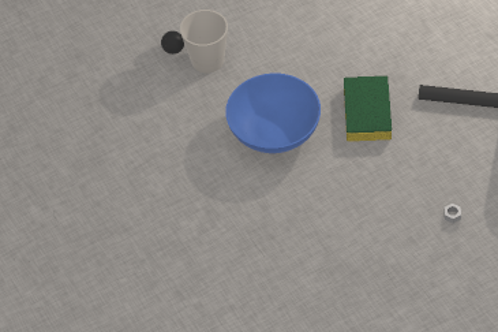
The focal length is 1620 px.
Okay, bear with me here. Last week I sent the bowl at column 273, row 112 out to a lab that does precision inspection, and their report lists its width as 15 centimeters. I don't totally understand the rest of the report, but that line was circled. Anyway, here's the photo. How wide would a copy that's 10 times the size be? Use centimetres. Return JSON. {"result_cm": 150}
